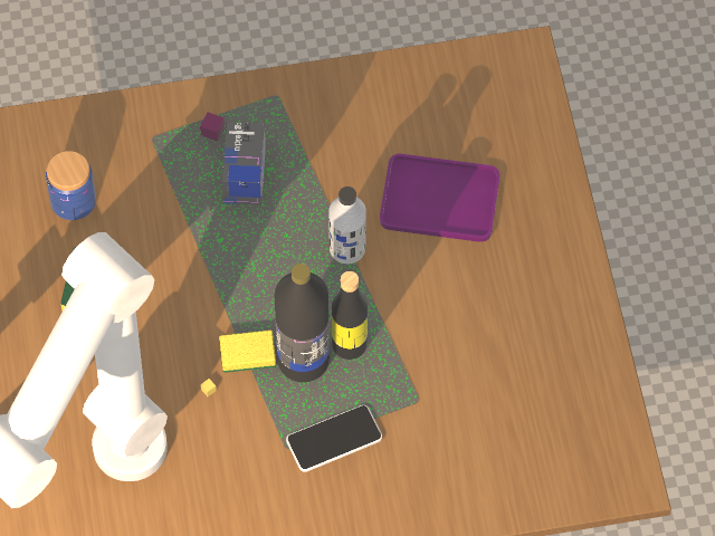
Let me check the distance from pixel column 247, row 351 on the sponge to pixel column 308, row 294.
roughly 0.27 metres

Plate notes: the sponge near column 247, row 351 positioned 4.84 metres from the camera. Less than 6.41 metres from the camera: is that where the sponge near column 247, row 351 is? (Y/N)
Y

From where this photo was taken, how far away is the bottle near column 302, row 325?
That's 4.66 metres.

